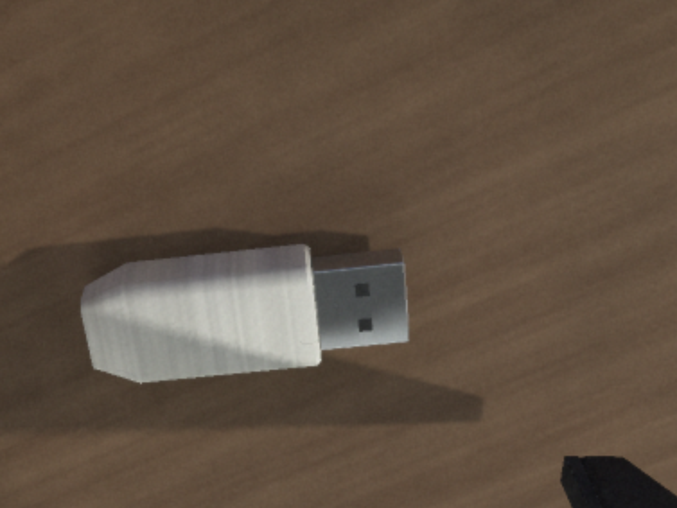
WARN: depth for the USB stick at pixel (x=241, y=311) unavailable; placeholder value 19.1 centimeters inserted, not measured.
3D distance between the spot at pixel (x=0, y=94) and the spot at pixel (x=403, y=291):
5.7 centimeters
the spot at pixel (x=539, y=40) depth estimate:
14.6 centimeters
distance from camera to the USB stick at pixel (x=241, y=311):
15 centimeters
